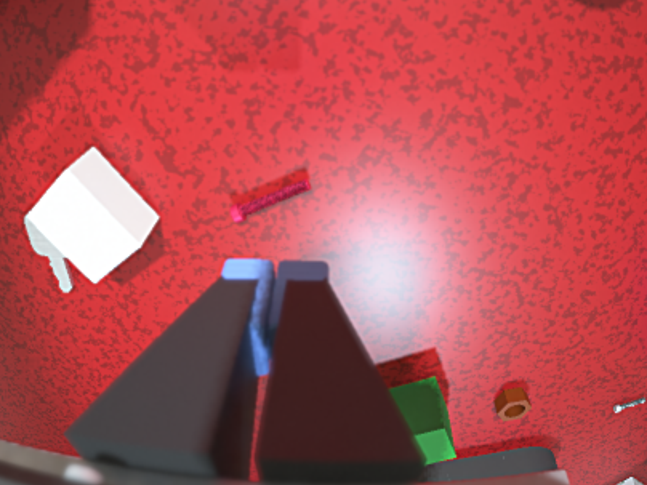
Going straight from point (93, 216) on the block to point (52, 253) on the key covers 4.9 centimeters.
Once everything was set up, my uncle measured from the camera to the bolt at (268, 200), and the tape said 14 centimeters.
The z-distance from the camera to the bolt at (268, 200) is 14 centimeters.
